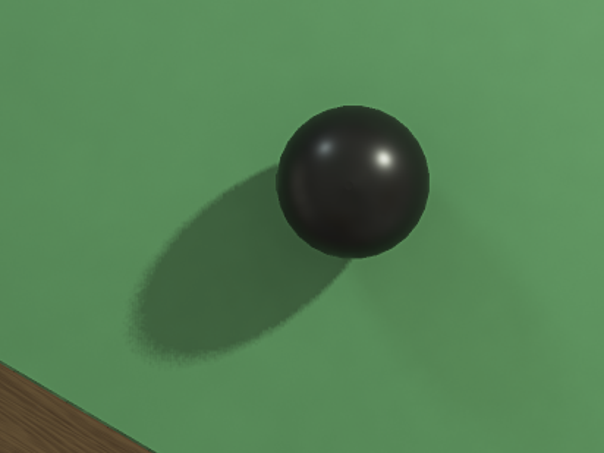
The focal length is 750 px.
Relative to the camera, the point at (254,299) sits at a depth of 0.24 m.
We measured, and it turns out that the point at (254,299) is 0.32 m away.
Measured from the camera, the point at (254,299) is 0.32 m away.
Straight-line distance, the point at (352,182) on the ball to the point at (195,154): 0.09 m.
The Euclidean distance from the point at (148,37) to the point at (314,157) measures 0.1 m.
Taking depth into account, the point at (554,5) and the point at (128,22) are 0.18 m apart.
